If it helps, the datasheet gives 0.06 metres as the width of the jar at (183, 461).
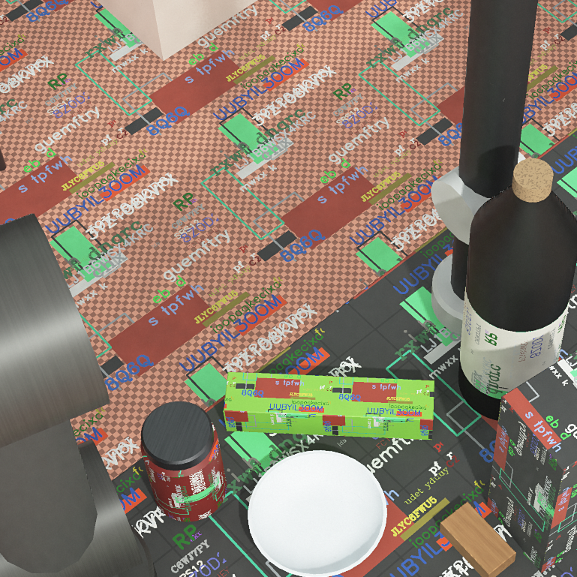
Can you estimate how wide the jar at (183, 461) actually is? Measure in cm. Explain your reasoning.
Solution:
True span: about 6.0 cm (as stated)
No estimate is needed, so the answer is 6.0 cm.
